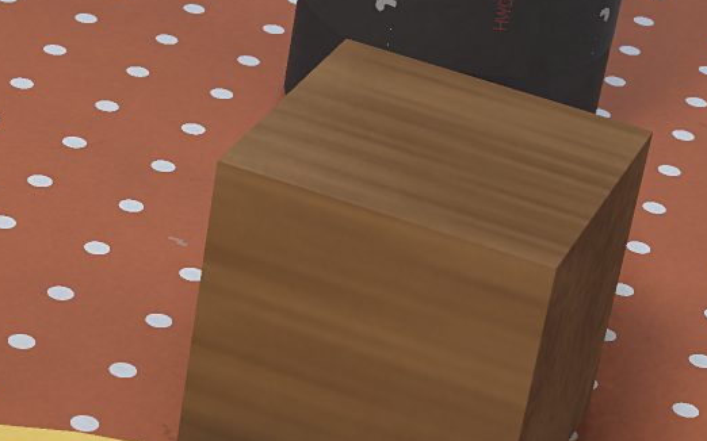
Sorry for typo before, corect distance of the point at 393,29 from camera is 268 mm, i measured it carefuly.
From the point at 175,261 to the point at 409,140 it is 41 mm.
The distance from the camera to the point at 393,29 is 268 mm.
